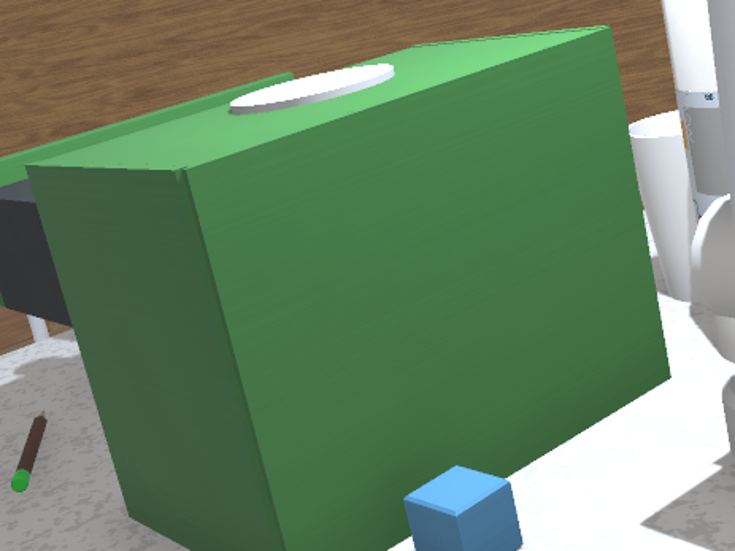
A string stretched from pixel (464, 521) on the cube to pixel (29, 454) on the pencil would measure 35.2 centimeters.
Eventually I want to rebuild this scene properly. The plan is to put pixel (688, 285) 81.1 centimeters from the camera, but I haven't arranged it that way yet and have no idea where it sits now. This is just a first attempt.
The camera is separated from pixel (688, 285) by 78.1 centimeters.
